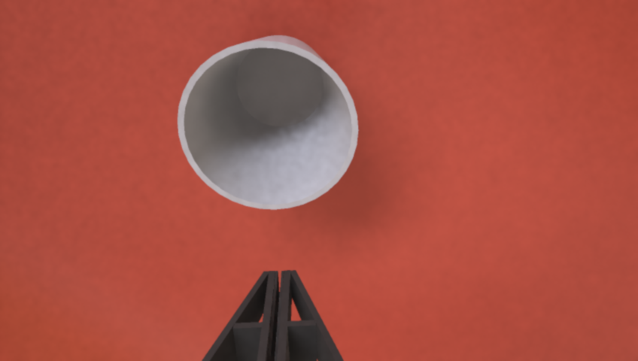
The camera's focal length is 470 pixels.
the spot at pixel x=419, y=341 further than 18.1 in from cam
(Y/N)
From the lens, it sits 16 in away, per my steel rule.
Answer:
N
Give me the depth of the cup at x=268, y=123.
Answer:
12.1 in from the camera.
